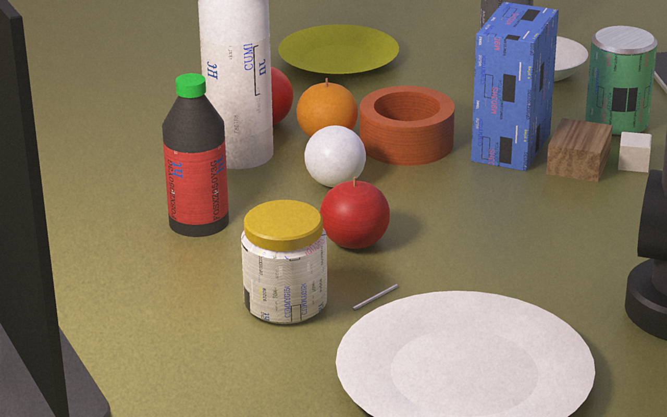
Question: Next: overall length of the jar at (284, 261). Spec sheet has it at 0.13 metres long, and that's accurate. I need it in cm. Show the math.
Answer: True size = 13.0 cm (as stated)
So the length is 13.0 cm.
